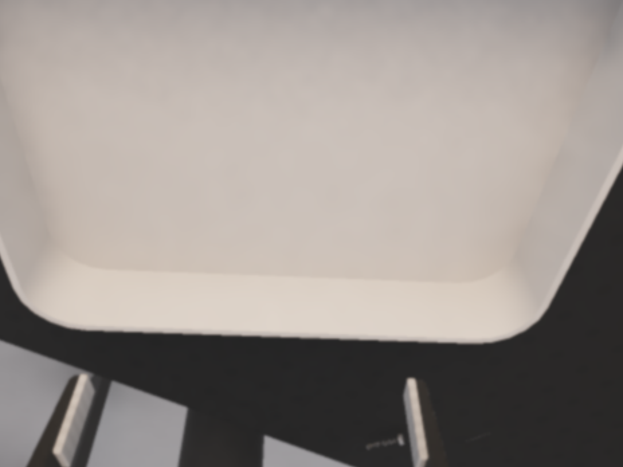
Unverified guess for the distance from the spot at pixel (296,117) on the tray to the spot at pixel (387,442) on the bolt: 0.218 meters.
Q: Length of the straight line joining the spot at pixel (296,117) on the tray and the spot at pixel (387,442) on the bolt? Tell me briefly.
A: Around 0.266 meters, point to point.
